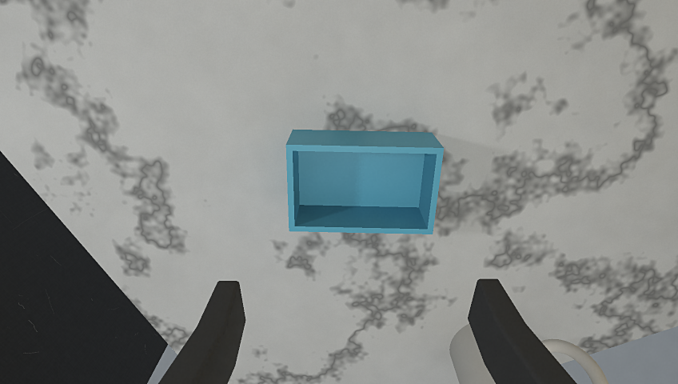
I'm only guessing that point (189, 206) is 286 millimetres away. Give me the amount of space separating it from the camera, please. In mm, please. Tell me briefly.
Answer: The camera sees point (189, 206) at a depth of 302 millimetres.
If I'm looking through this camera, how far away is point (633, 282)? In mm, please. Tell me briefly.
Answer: Relative to the camera, point (633, 282) sits at a depth of 327 millimetres.
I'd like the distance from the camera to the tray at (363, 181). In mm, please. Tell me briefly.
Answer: Relative to the camera, the tray at (363, 181) sits at a depth of 290 millimetres.
